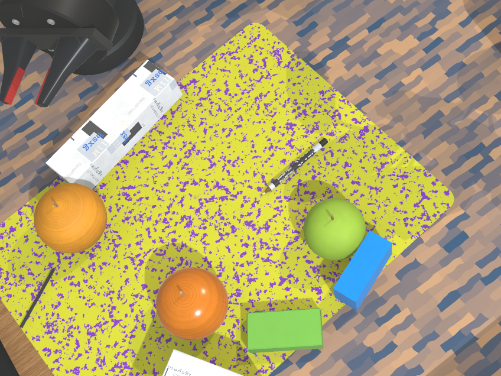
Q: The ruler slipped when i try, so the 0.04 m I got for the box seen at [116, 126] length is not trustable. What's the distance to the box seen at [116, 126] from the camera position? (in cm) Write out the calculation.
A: Real size ≈ 17.3 cm
Opposite edges: (64, 180), (168, 74)
Apparent size = √((168 - 64)² + (180 - 74)²) = 148 px
Focal length ≈ 700 px
Distance = focal length × real size / apparent size = 700 × 17.3 / 148 = 81.8 cm
